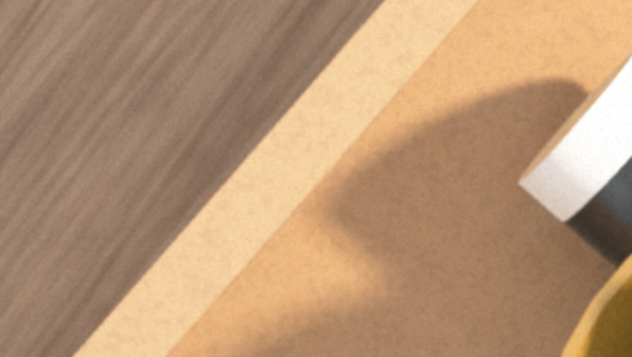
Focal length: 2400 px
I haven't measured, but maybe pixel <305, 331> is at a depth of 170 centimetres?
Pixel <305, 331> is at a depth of 64 centimetres.
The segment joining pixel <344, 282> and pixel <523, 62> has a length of 7.6 centimetres.
